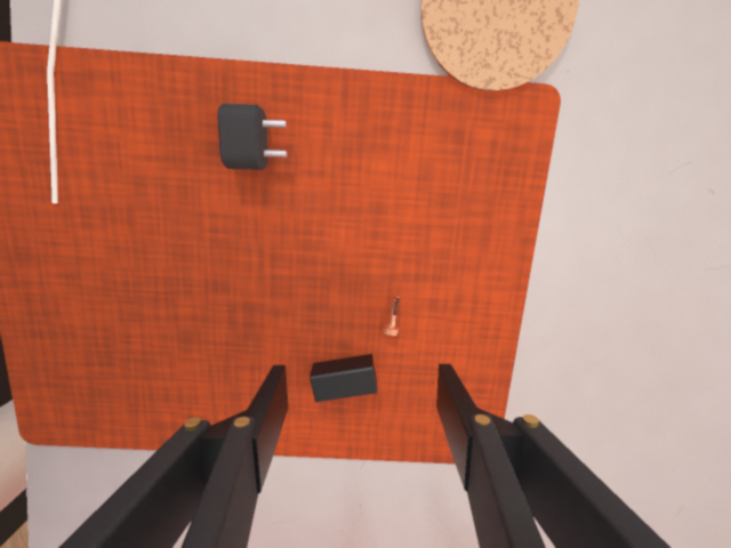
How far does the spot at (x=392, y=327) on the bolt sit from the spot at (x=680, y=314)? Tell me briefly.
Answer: About 237mm.
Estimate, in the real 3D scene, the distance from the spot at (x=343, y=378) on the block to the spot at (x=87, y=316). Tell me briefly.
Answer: Roughly 208mm.
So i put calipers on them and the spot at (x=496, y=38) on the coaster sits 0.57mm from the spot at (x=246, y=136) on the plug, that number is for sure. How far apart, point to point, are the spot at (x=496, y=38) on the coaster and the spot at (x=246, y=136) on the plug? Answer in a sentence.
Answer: About 177mm, going by the photo. Is 0.57mm a typo?
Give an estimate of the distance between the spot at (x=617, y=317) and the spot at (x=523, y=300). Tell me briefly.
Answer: Straight line: 82mm.
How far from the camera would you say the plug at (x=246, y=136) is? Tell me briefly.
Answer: Roughly 233mm.
